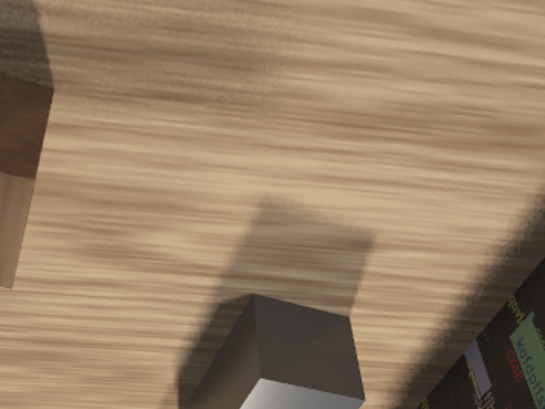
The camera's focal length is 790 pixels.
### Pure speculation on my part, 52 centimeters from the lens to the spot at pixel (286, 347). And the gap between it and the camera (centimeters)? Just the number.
26.2

